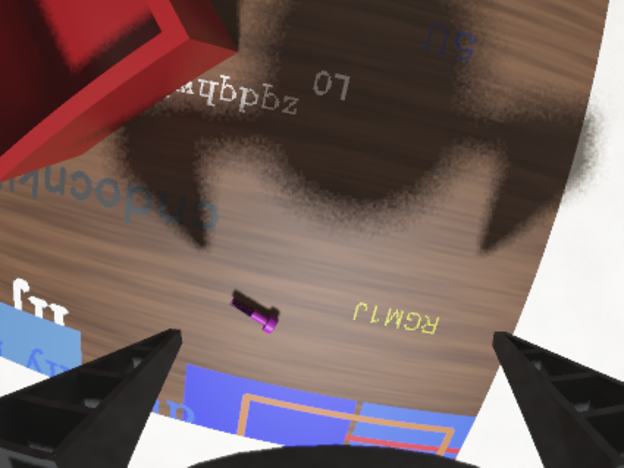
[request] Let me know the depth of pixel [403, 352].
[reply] About 19.2cm
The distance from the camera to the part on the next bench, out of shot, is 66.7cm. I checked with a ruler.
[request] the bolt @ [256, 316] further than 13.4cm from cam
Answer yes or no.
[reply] Yes
